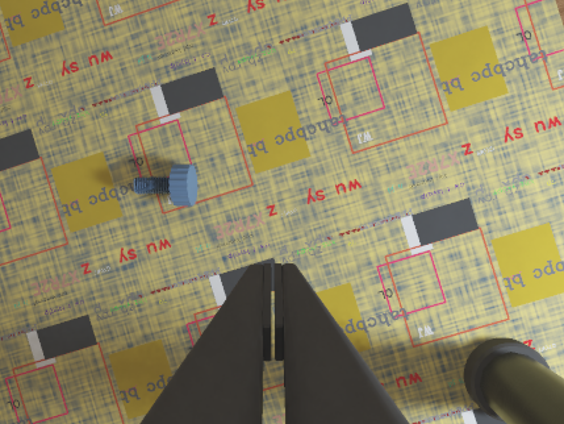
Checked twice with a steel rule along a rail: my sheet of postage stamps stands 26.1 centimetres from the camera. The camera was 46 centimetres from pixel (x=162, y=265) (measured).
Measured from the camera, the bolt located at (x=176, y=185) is 41.1 centimetres away.
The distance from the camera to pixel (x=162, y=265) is 46 centimetres.
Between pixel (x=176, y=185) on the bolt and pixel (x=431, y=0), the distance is 36.6 centimetres.
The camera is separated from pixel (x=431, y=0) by 44.9 centimetres.
